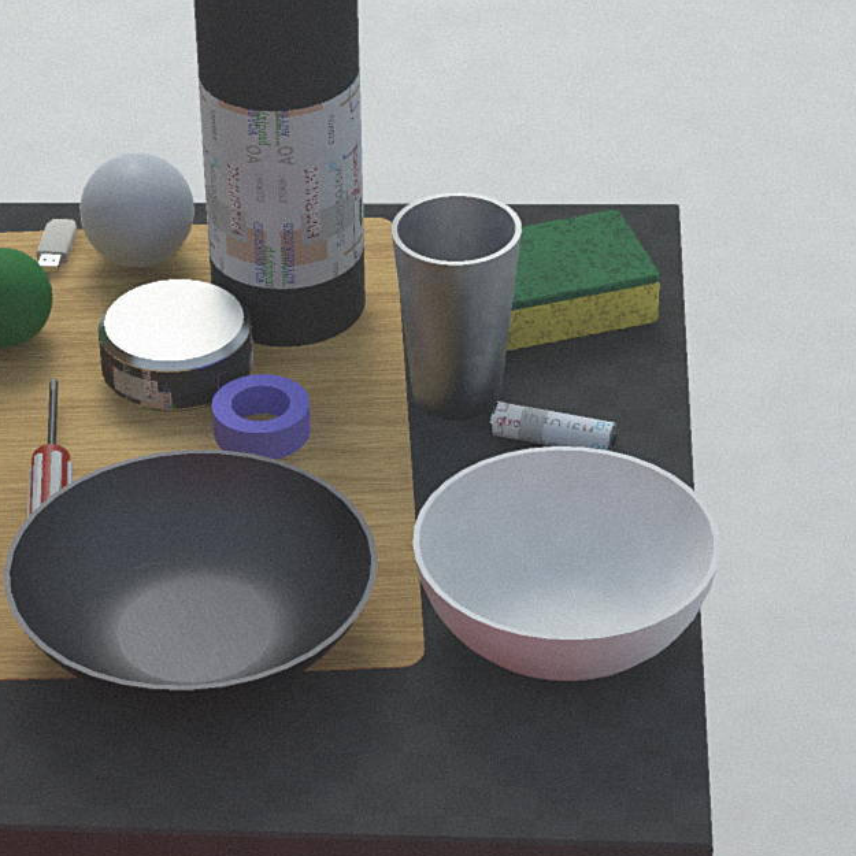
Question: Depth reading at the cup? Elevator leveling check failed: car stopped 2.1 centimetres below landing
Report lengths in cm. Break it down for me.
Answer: Actual size ≈ 12.2 cm
Edges: (456, 193), (456, 419)
Size in pixels = 419 − 193 = 226 px
Focal length ≈ 3160 px
Depth = focal length × actual size ÷ size in pixels = 3160 × 12.2 ÷ 226 = 170.6 cm
